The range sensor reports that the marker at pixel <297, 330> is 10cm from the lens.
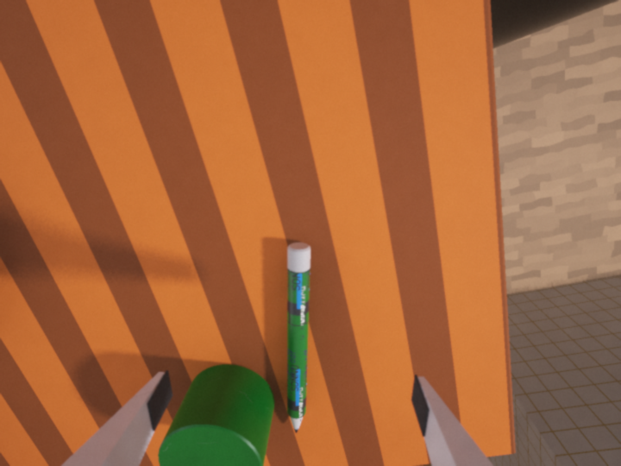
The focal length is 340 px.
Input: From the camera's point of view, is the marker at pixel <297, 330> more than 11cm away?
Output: No.
